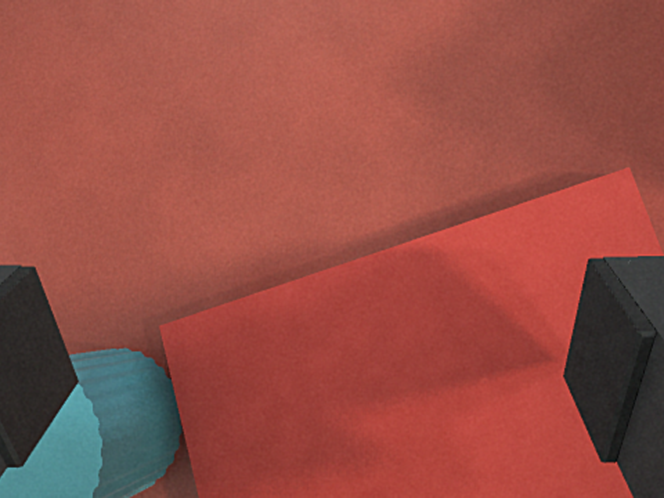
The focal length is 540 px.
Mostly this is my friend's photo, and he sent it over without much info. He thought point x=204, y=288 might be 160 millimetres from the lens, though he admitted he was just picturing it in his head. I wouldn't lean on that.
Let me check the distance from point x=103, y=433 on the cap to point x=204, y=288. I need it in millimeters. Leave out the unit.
39
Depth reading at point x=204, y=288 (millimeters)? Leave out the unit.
135
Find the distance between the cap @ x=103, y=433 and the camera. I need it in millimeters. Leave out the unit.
111
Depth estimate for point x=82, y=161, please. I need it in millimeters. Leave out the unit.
151
